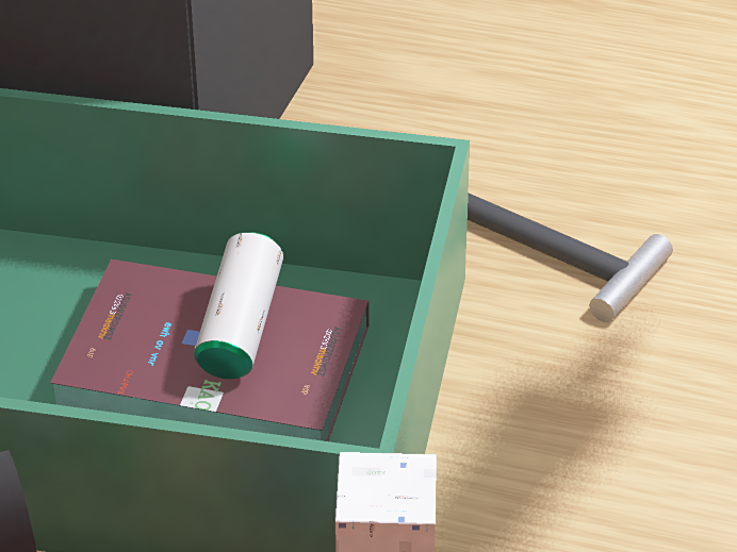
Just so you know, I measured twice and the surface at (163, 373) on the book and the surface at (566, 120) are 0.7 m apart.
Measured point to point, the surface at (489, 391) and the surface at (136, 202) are 0.48 m apart.
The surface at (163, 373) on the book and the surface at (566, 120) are 0.7 m apart.
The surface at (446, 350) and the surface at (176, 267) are 0.36 m apart.
